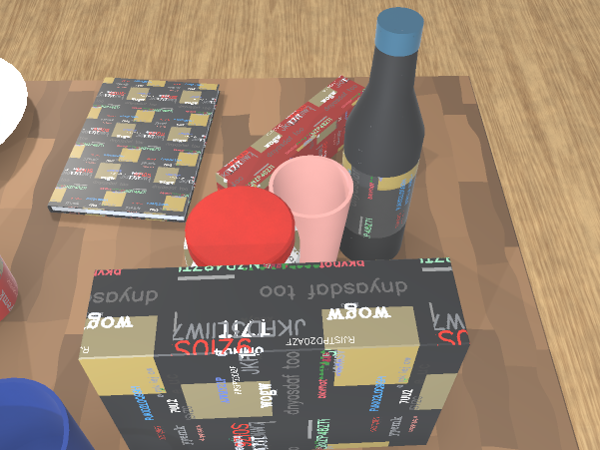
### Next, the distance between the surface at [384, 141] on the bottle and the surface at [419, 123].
3.1 centimeters

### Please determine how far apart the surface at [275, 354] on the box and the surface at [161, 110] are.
41.2 centimeters

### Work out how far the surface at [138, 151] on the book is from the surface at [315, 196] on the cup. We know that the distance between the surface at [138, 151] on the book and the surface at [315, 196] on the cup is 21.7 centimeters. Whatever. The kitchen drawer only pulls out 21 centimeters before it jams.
21.7 centimeters

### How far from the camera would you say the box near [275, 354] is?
35.7 centimeters

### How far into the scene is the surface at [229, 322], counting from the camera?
36.4 centimeters

